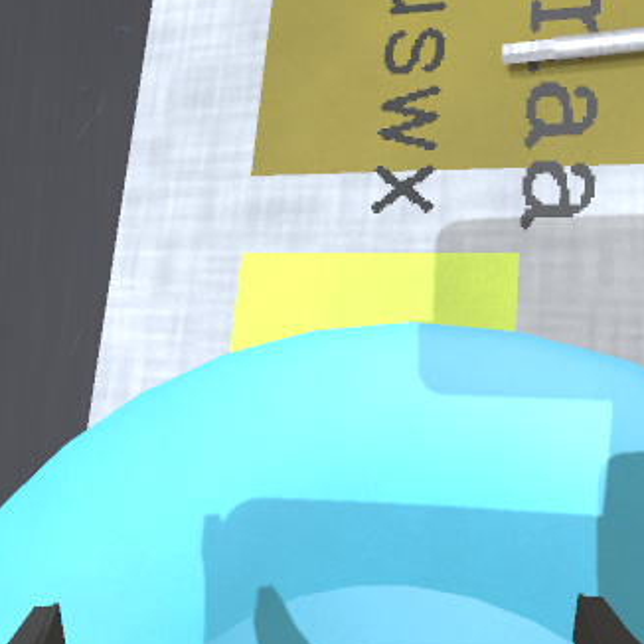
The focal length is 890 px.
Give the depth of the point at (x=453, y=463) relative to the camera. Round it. 15 centimeters
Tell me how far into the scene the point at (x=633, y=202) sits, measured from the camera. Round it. 16 centimeters
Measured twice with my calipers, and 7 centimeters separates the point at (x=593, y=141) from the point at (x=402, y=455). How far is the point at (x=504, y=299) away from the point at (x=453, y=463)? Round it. 3 centimeters
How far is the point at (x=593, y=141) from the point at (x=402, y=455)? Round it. 7 centimeters
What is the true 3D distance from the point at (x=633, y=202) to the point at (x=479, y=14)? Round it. 5 centimeters
